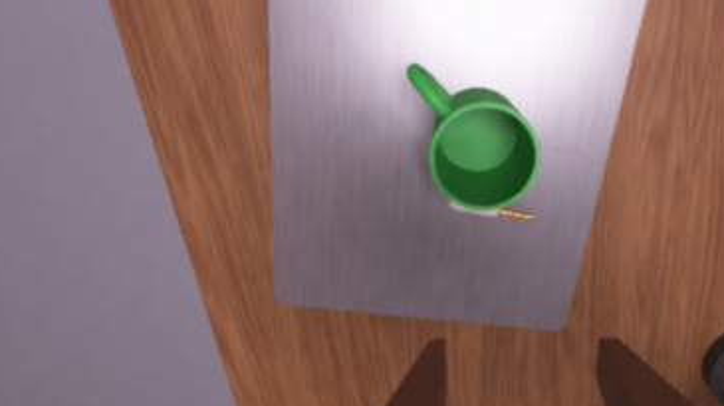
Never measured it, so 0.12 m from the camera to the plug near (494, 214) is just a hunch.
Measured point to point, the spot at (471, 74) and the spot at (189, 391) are 1.66 m apart.
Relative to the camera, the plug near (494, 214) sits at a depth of 0.36 m.
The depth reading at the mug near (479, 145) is 0.35 m.
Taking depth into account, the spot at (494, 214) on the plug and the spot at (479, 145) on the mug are 0.06 m apart.
